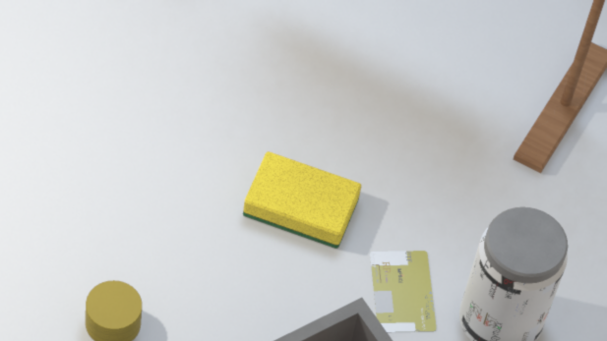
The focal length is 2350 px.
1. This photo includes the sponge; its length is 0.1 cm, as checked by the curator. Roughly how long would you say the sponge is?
That 0.1 cm doesn't fit this picture. I'd estimate 0.1 m.
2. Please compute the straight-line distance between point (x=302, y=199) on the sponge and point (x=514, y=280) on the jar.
0.24 m
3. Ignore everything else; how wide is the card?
0.05 m
